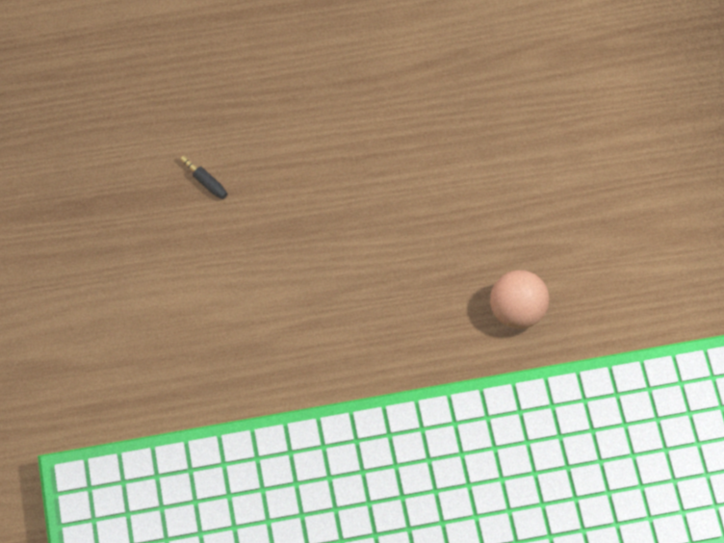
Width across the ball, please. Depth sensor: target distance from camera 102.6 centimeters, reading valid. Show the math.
Distance ≈ 102.6 cm (your figure)
Edge pixels: (499, 320), (540, 279)
Size in the image = √((540 − 499)² + (320 − 279)²) = 58 px
Focal length ≈ 1770 px
Actual size = distance × size in the image / focal length = 102.6 × 58 / 1770 = 3.4 cm
